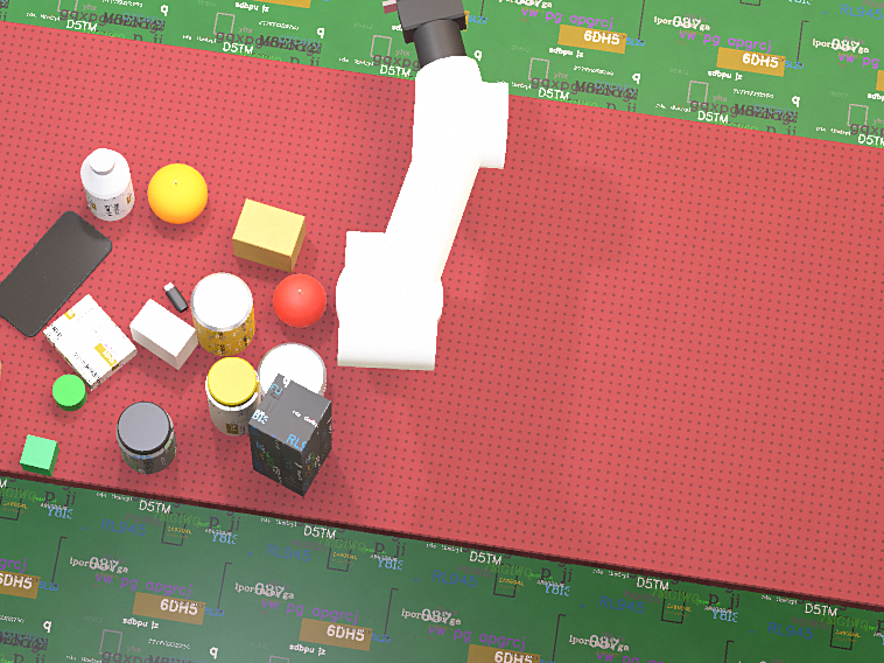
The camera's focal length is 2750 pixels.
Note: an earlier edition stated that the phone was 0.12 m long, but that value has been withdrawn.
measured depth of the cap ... 3.33 m
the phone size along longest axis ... 0.16 m
